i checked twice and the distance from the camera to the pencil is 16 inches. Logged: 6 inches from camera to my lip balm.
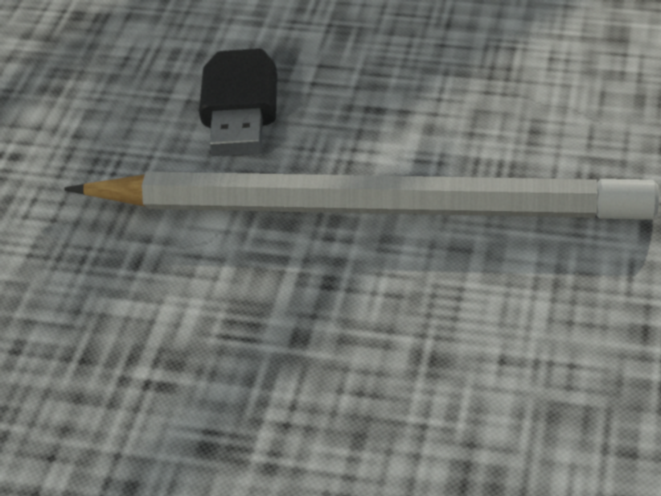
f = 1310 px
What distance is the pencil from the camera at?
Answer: 16 inches.
